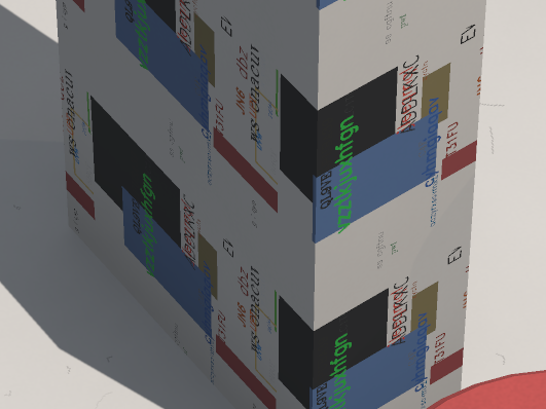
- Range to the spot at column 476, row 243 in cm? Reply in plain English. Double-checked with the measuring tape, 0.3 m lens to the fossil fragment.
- Measured from the camera, the spot at column 476, row 243 is 79.2cm away.
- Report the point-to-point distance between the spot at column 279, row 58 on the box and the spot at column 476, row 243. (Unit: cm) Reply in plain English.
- The Euclidean distance from the spot at column 279, row 58 on the box to the spot at column 476, row 243 measures 13.4cm.
